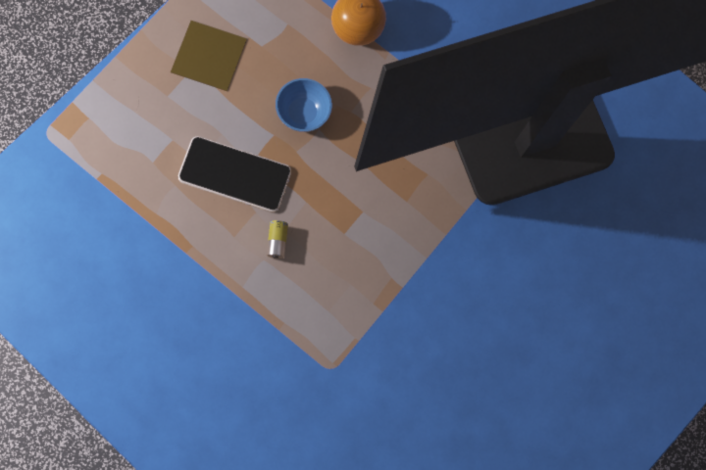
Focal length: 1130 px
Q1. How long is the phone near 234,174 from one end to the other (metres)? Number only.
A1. 0.15

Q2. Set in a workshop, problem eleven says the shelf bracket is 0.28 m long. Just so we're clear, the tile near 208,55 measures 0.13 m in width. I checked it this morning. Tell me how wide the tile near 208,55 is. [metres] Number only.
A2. 0.13

